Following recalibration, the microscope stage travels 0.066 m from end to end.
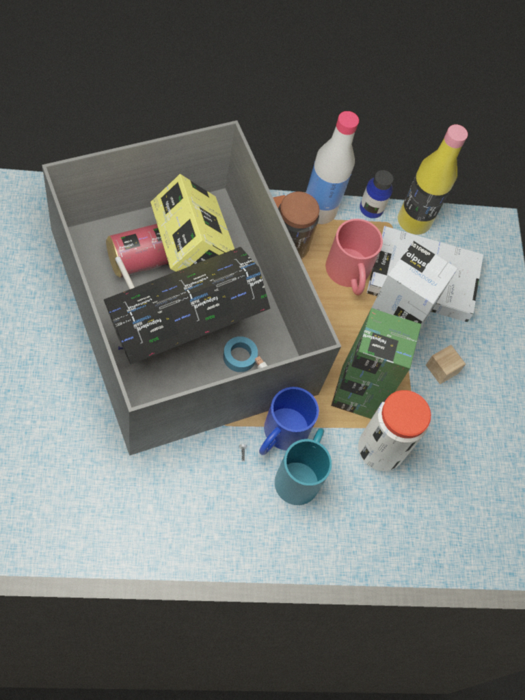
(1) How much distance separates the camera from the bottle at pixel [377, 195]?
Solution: approx. 1.5 m
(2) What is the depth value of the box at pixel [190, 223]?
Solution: approx. 1.3 m
